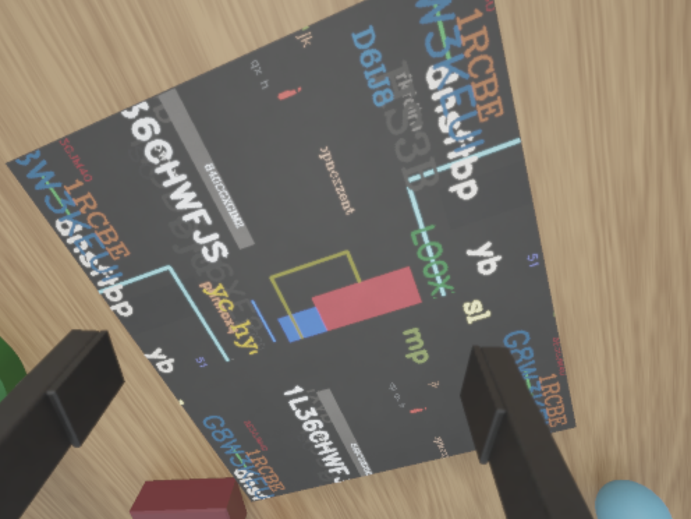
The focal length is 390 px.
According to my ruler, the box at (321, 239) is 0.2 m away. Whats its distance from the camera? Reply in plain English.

It's 0.2 m, as stated.

